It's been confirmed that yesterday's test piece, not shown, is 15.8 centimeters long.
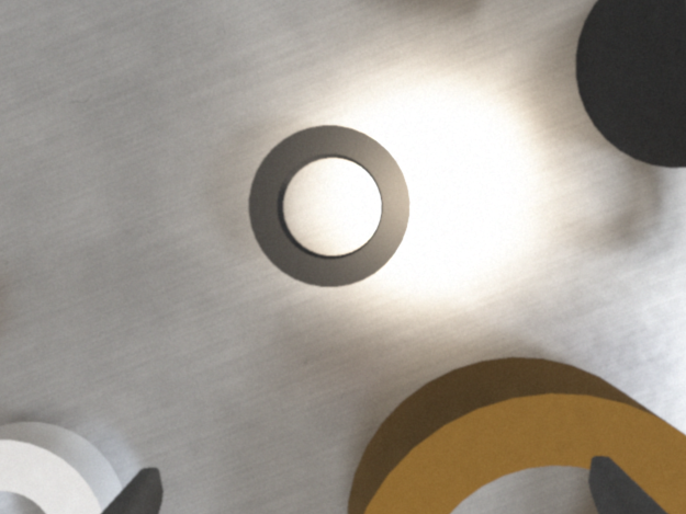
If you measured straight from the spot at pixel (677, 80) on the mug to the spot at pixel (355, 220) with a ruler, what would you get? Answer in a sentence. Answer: A string stretched from the spot at pixel (677, 80) on the mug to the spot at pixel (355, 220) would measure 10.6 centimeters.
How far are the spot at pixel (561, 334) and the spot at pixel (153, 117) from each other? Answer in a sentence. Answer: The spot at pixel (561, 334) and the spot at pixel (153, 117) are 15.3 centimeters apart.
